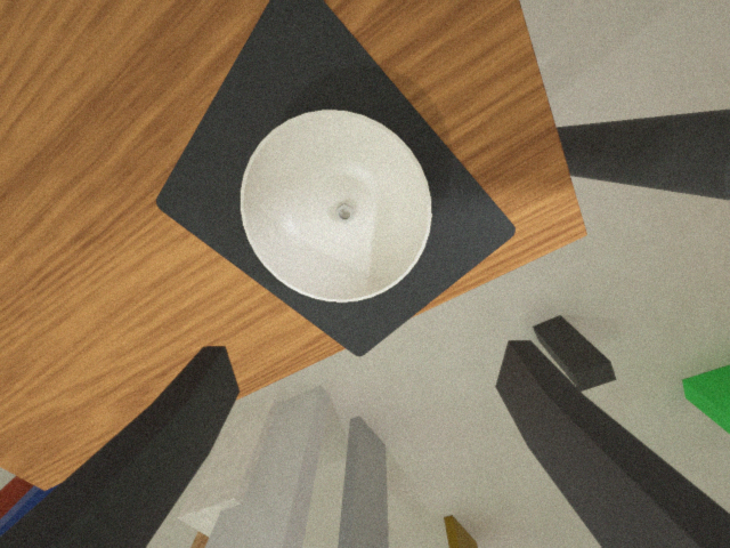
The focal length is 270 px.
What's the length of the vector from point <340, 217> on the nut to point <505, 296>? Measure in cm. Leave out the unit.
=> 137.1
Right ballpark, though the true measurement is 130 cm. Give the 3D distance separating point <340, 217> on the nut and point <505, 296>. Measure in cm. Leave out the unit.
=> 130
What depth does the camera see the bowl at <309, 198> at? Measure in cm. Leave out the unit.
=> 28.9
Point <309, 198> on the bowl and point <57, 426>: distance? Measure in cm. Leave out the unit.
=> 64.1
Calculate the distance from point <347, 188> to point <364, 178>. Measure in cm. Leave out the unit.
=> 2.1
